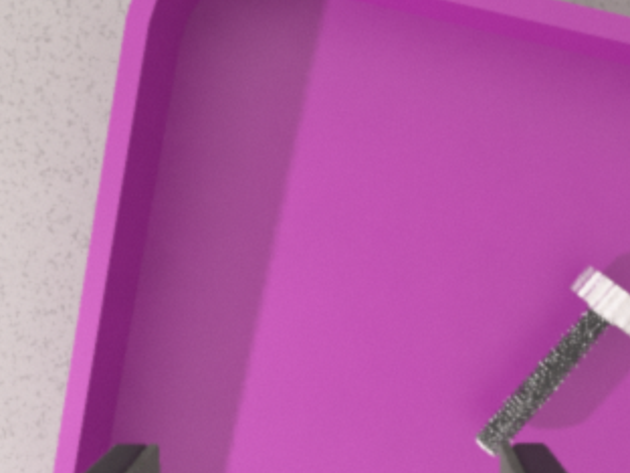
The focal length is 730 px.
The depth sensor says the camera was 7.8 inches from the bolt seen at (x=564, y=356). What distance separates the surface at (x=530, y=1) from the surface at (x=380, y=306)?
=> Around 3.6 inches
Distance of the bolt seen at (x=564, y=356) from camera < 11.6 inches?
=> Yes
